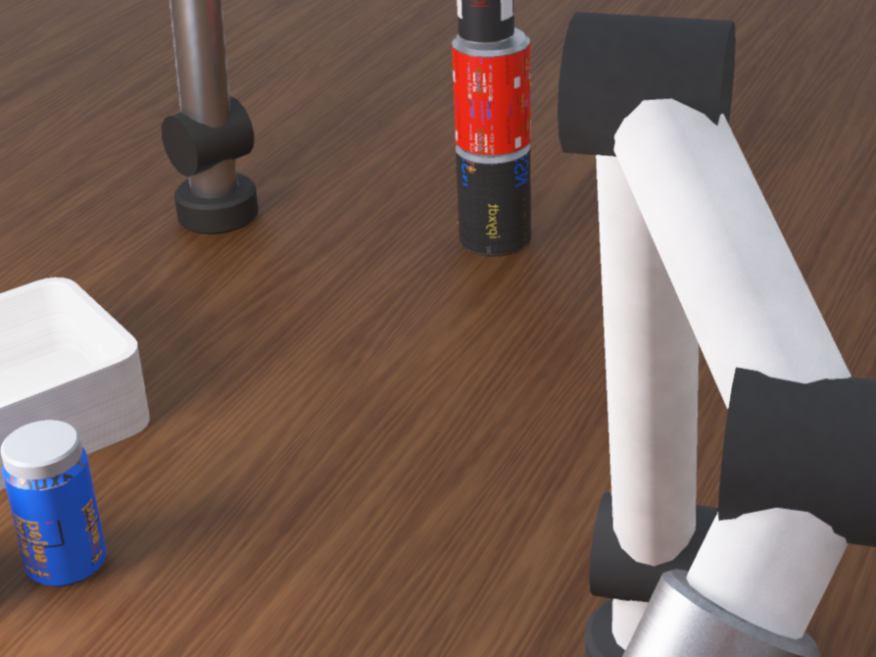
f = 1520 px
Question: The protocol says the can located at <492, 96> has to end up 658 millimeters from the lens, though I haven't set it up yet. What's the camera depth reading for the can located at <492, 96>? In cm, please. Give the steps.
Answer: Real span ≈ 11.0 cm
Edges: (491, 46), (495, 157)
Span in the image = √((495 - 491)² + (157 - 46)²) = 111 px
Depth = focal length × real span / span in the image = 1520 × 11.0 / 111 = 150.6 cm
